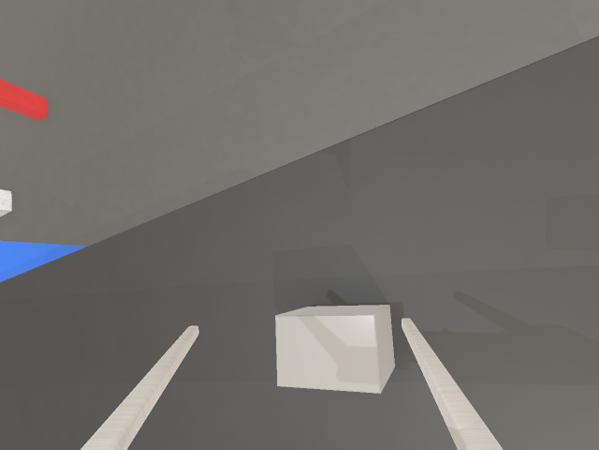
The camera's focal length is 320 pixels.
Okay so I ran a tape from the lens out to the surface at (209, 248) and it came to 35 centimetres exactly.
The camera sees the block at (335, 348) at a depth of 21.5 centimetres.
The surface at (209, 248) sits 35 centimetres from the camera.
